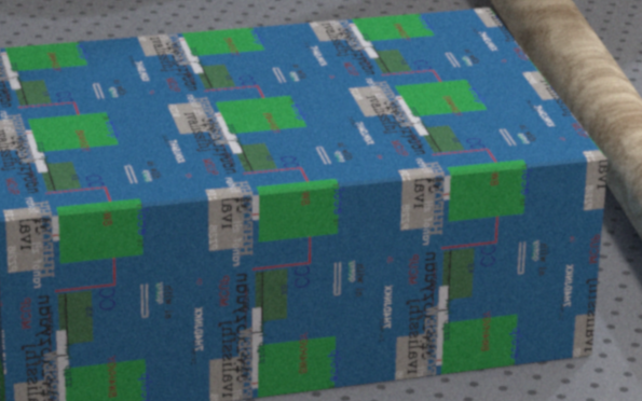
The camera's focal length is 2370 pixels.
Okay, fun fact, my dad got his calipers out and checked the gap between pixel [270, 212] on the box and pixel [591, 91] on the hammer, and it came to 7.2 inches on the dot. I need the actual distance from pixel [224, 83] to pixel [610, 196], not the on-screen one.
About 5.7 inches
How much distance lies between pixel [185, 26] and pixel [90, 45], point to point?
About 6.7 inches
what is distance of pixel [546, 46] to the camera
About 31.6 inches
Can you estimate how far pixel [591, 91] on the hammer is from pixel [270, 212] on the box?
7.2 inches
